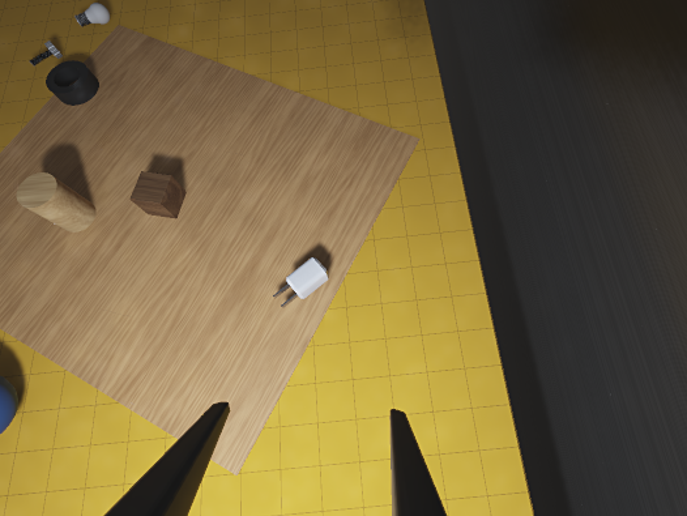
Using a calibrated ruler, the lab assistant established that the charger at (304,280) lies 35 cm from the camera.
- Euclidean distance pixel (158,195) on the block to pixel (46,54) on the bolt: 30 cm
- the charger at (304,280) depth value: 35 cm
